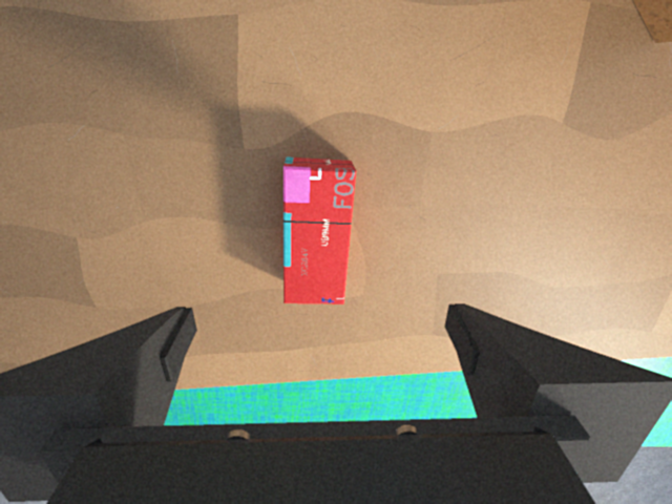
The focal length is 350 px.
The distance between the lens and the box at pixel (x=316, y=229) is 15 centimeters.
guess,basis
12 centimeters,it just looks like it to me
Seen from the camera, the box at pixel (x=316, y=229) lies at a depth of 15 centimeters.
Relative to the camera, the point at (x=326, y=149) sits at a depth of 15.6 centimeters.
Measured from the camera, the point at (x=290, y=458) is 6.4 centimeters away.
